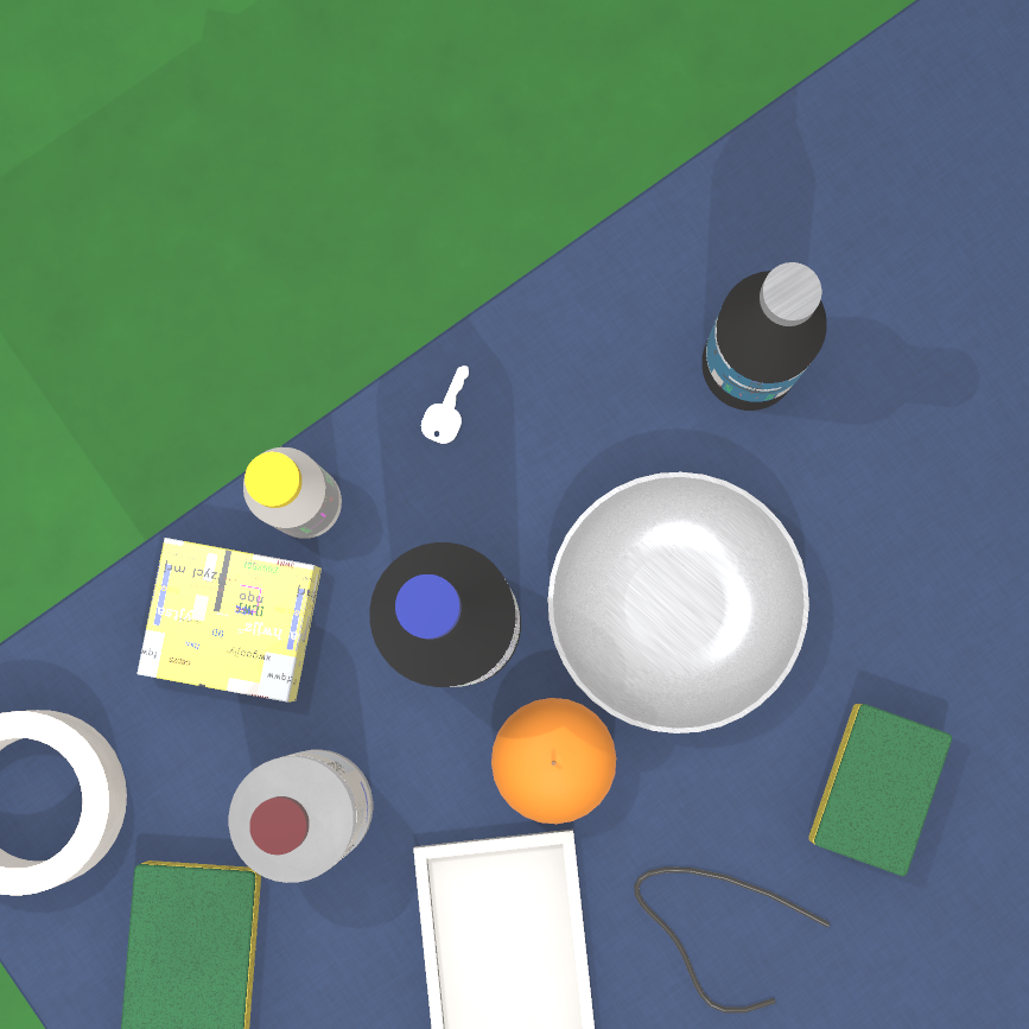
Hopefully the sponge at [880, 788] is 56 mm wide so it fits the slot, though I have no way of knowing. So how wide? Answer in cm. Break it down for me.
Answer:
Distance from the camera ≈ 119.2 cm
Edge pixels: (830, 772), (929, 805)
Apparent span = √((929 − 830)² + (805 − 772)²) = 104 px
Focal length ≈ 2000 px
True span = distance from the camera × apparent span ÷ focal length = 119.2 × 104 ÷ 2000 = 6.2 cm
